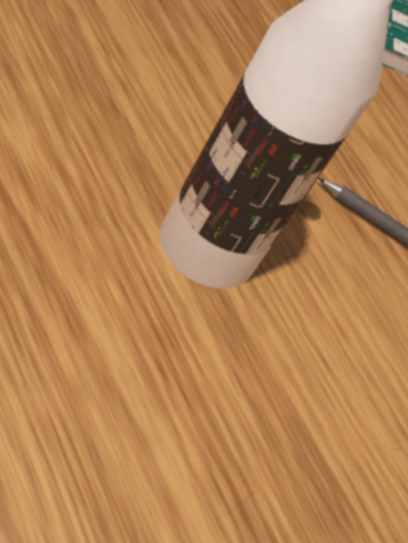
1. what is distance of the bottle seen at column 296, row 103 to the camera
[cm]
The camera is 56 cm from the bottle seen at column 296, row 103.
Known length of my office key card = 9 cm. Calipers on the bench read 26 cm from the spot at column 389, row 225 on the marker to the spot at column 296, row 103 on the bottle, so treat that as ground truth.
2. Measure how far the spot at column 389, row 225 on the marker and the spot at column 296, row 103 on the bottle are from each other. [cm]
It comes to 26 cm.
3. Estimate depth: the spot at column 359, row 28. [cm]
55 cm from the camera.
